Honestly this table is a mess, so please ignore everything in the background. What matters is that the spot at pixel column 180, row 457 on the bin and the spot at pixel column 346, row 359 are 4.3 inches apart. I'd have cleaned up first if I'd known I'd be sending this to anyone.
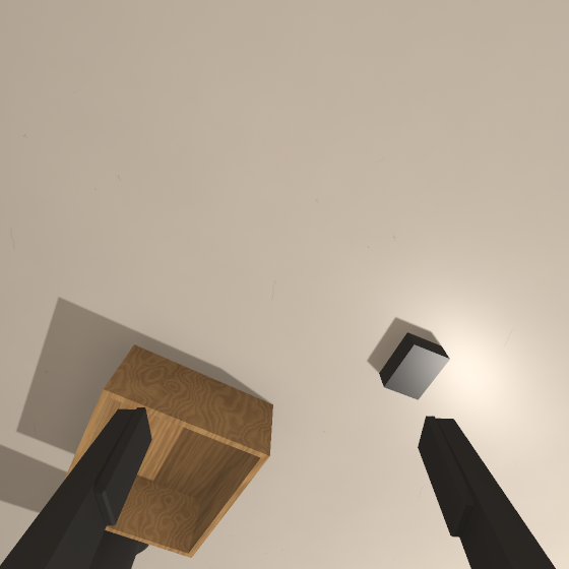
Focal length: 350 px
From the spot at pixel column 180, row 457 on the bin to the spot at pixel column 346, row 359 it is 4.3 inches.
